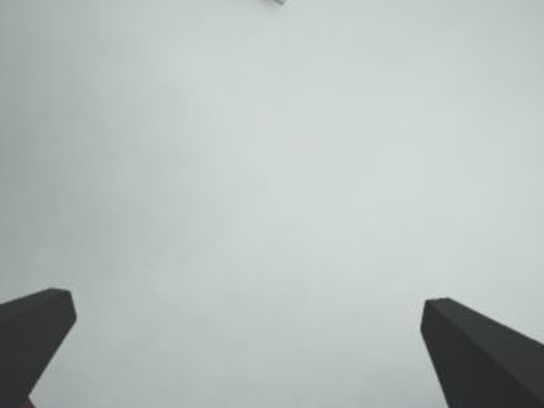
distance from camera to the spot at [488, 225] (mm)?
About 188 millimetres
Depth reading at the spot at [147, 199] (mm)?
About 192 millimetres
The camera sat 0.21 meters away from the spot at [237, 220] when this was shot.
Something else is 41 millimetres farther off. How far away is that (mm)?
251 millimetres
